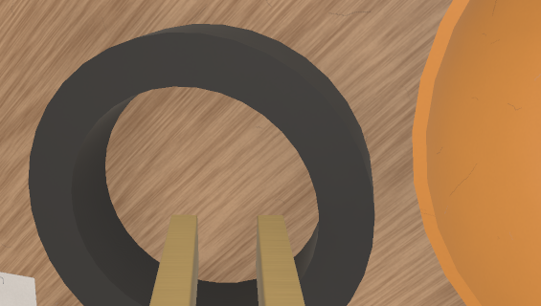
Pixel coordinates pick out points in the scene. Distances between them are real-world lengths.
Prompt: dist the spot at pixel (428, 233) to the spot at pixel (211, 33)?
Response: ~74 mm

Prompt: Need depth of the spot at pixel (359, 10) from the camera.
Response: ~157 mm

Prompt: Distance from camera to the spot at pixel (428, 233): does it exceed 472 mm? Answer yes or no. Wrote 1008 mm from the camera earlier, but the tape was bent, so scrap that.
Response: no

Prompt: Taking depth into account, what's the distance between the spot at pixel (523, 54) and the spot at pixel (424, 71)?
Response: ~41 mm

